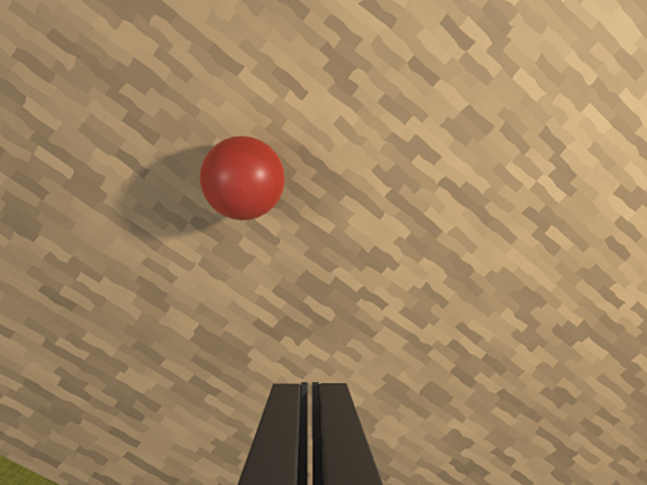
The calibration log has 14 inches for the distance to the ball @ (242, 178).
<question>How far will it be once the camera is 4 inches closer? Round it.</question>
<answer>It works out to 10 inches.</answer>
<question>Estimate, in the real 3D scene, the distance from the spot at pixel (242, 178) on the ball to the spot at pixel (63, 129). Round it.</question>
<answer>It comes to 5 inches.</answer>
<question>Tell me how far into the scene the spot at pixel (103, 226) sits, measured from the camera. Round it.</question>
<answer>That's 16 inches.</answer>
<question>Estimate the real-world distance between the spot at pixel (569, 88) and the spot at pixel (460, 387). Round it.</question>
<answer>I get 10 inches.</answer>
